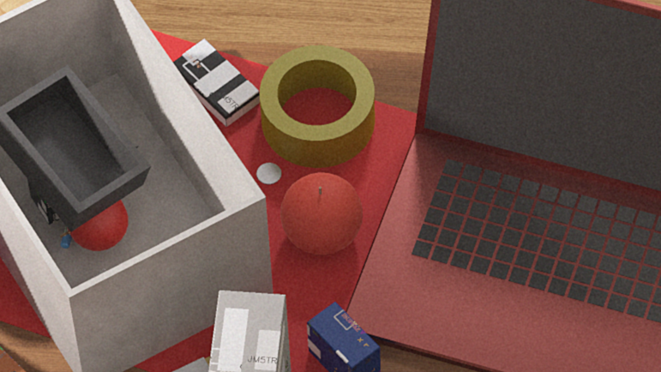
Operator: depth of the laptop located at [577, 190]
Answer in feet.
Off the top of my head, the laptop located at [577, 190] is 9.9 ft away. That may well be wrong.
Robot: 10.5
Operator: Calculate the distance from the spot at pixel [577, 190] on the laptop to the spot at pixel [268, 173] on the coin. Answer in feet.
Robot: 1
